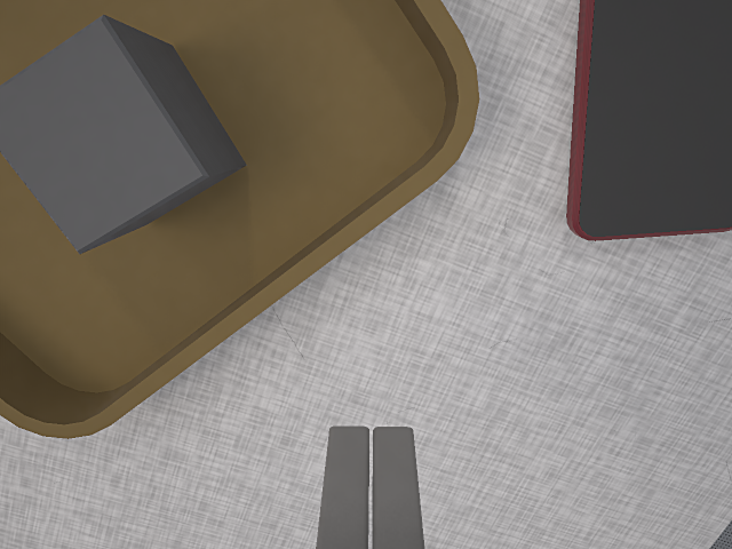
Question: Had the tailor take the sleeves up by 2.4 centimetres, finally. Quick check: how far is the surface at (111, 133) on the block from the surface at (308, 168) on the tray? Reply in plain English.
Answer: The straight-line distance between the surface at (111, 133) on the block and the surface at (308, 168) on the tray is 6.7 centimetres.

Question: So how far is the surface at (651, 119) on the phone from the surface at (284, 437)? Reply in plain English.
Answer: Taking depth into account, the surface at (651, 119) on the phone and the surface at (284, 437) are 19.5 centimetres apart.

